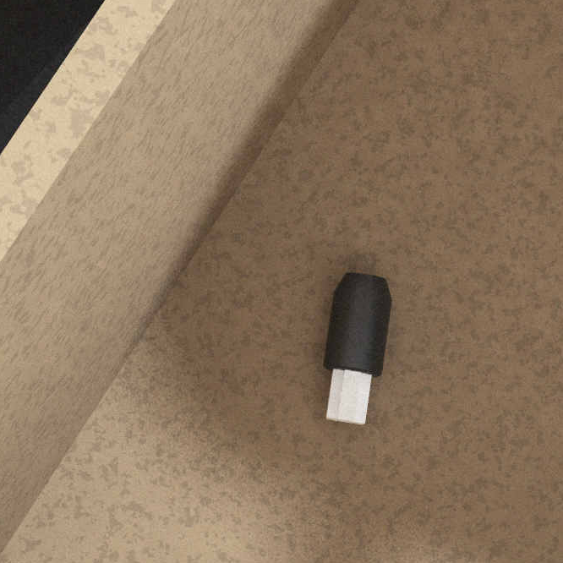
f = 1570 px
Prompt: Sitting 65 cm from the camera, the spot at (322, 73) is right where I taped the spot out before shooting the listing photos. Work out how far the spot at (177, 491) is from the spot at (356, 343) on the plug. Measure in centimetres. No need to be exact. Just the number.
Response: 9

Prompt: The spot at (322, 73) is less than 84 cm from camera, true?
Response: Yep.

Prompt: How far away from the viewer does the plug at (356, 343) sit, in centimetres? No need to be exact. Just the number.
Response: 61

